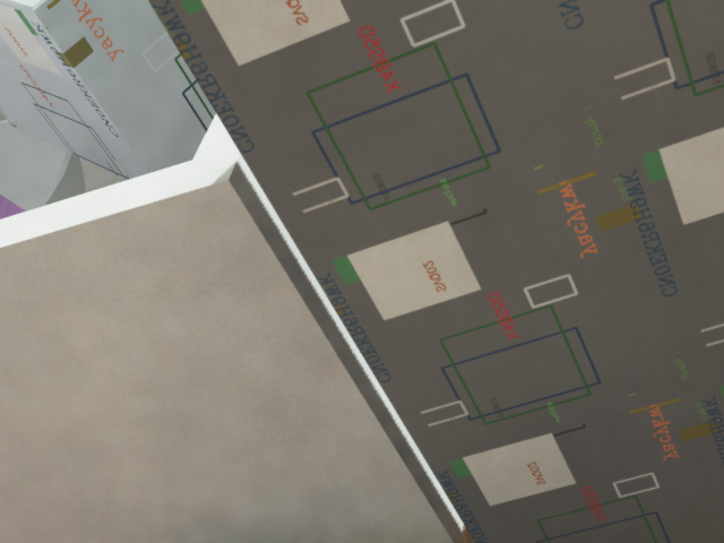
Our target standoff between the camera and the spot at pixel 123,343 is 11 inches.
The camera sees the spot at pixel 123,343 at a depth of 9.3 inches.
